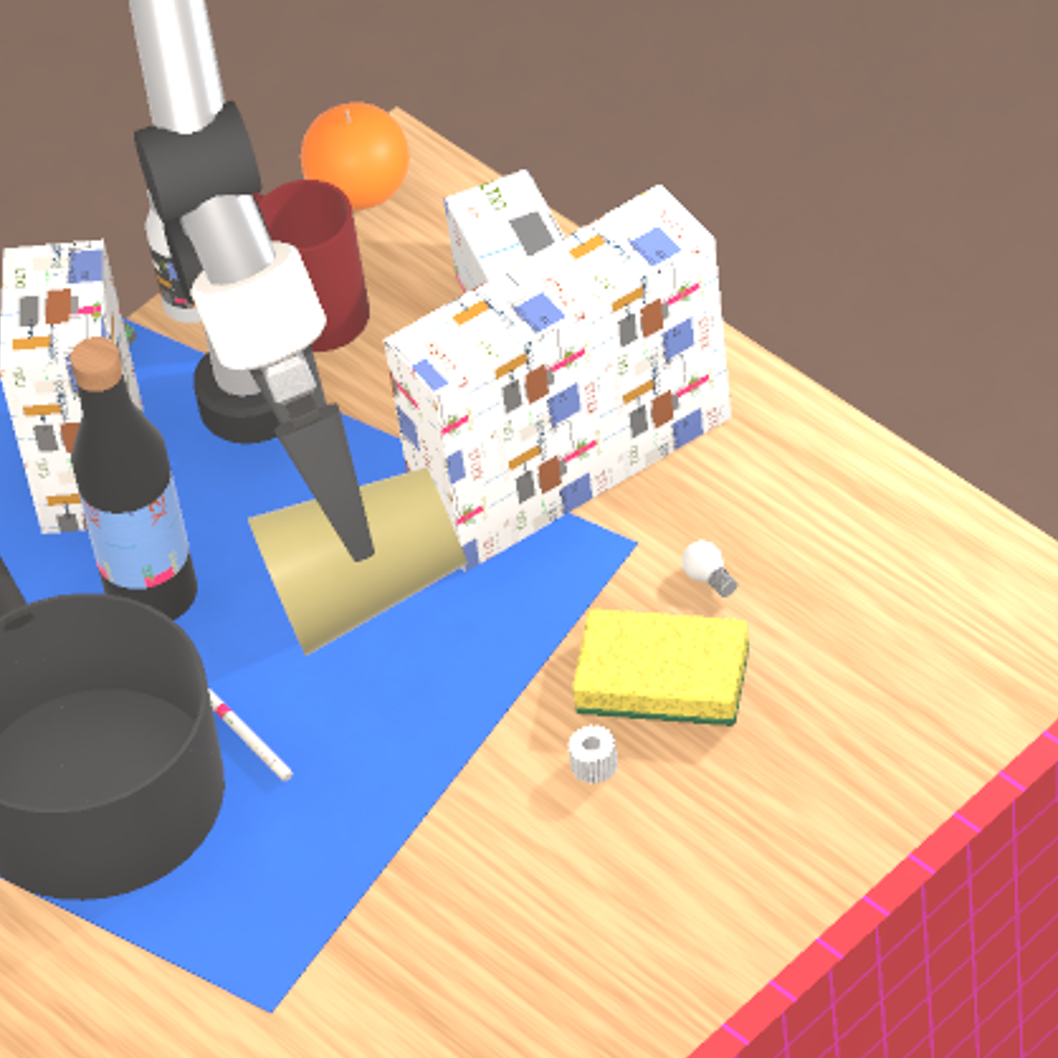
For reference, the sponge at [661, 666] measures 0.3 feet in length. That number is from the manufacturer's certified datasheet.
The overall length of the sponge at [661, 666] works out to 0.3 feet.
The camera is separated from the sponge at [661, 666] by 9.1 feet.
